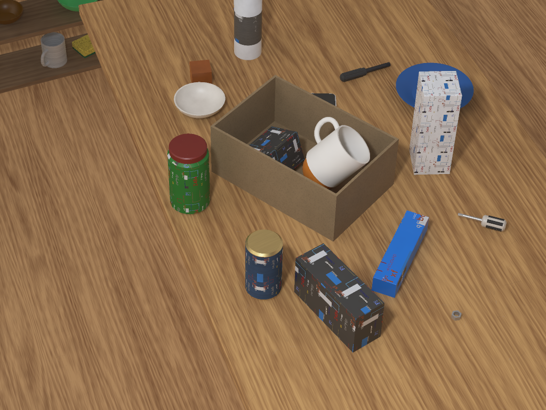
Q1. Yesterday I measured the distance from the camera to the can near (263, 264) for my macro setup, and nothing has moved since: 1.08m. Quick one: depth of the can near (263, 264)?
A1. 1.08m

